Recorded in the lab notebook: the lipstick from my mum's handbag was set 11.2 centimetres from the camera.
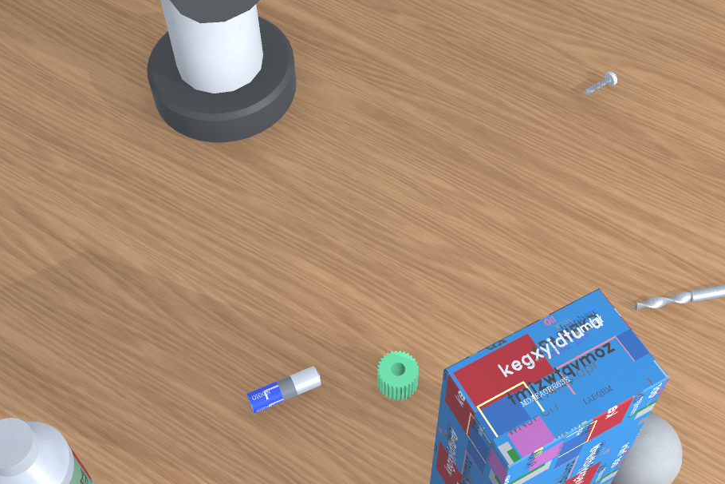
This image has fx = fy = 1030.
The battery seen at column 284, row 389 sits 69.5 centimetres from the camera.
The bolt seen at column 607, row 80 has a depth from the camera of 84.6 centimetres.
